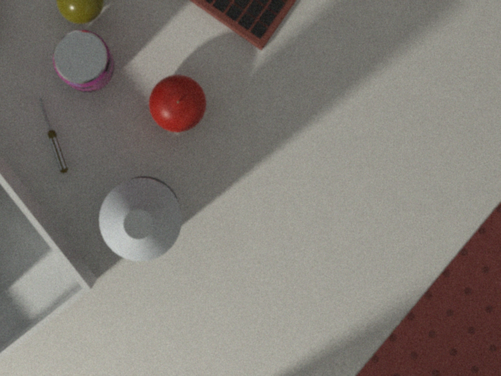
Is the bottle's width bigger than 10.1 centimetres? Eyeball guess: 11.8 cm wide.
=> nope
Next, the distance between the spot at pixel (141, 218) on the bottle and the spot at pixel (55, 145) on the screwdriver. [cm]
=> around 33 centimetres
